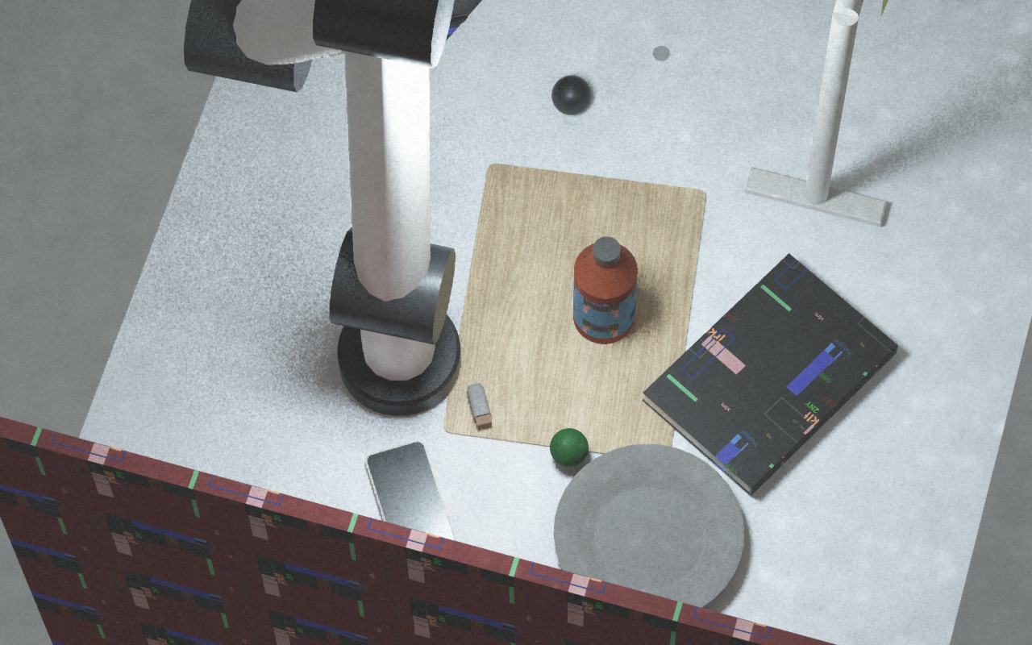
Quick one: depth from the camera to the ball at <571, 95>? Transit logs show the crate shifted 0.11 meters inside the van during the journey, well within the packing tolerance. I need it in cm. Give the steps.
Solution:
Real span ≈ 4.5 cm
Edge pixels: (551, 95), (591, 95)
Apparent span = 591 − 551 = 40 px
Focal length ≈ 3240 px
Distance = focal length × real span ÷ apparent span = 3240 × 4.5 ÷ 40 = 364.5 cm
